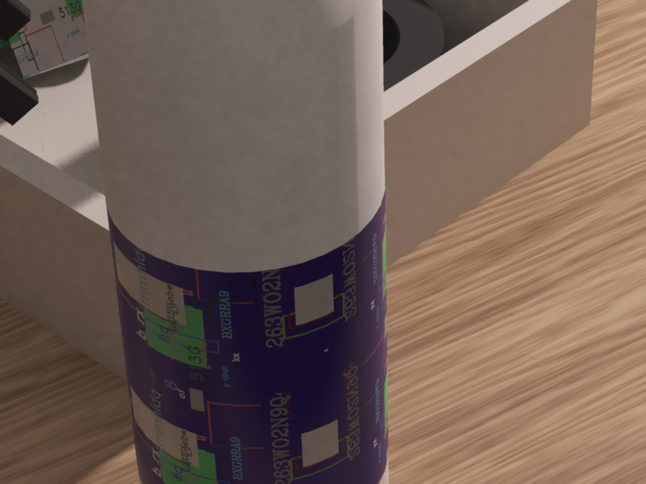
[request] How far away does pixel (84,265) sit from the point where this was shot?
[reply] 780 millimeters
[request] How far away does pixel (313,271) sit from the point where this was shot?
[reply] 612 millimeters
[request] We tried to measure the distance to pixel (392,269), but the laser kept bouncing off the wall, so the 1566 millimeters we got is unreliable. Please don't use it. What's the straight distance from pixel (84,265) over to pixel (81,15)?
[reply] 96 millimeters
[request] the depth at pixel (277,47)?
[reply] 559 millimeters
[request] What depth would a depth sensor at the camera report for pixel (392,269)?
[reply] 851 millimeters
